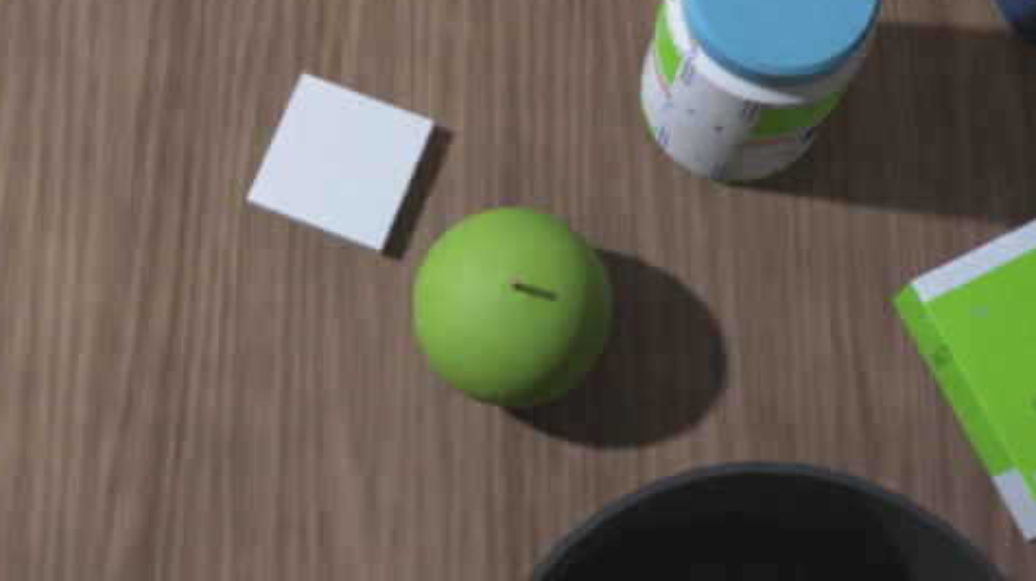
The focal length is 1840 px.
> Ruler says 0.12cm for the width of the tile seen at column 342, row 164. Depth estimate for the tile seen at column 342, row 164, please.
roughly 62.8cm
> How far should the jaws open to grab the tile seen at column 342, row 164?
About 5cm, going by the photo. Is 0.12cm a typo?
